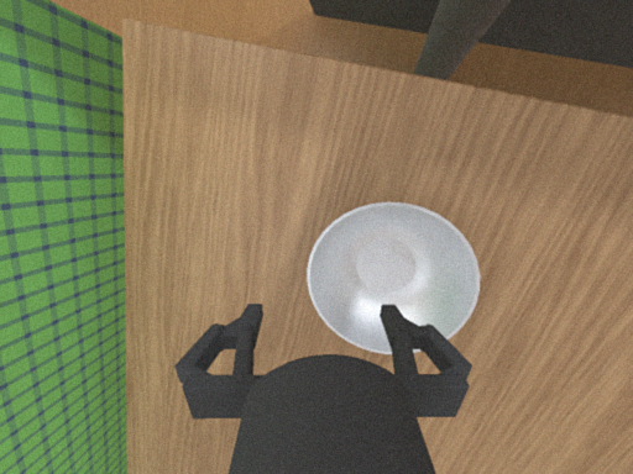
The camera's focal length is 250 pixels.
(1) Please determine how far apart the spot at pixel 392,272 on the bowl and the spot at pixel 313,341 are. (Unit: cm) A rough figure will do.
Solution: Roughly 15 cm in a straight line.
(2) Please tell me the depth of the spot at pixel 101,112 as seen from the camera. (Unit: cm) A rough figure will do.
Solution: It's about 42 cm away.
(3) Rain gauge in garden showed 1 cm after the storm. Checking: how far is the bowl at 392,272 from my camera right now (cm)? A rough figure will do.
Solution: Roughly 29 cm.
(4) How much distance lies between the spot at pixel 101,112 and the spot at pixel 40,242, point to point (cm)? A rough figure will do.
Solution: Approximately 23 cm.
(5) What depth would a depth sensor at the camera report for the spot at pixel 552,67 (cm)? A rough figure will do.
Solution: 71 cm.
